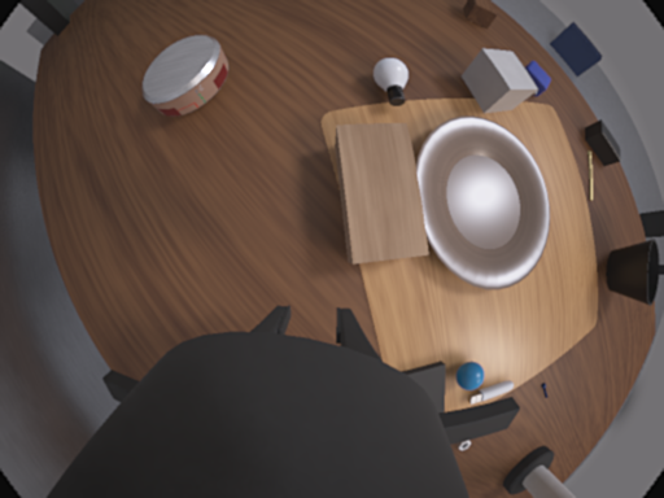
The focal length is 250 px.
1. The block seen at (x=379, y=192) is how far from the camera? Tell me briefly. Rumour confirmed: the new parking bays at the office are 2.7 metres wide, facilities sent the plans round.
Estimated at 0.149 metres.
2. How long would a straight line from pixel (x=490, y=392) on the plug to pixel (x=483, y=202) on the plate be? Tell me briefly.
Around 0.174 metres.
